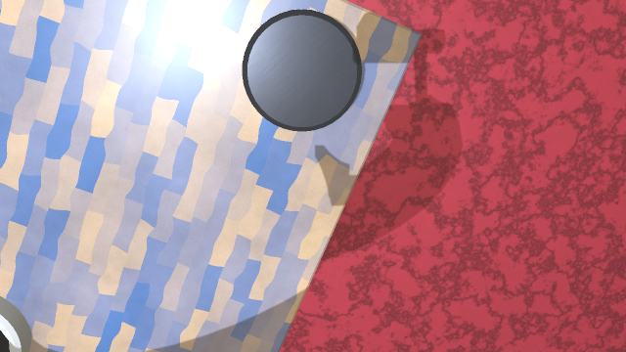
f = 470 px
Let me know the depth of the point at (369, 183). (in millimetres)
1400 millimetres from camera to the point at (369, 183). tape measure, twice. 1400
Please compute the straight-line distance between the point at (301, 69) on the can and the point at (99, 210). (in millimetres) 227
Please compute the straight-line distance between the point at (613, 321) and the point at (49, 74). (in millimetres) 1823
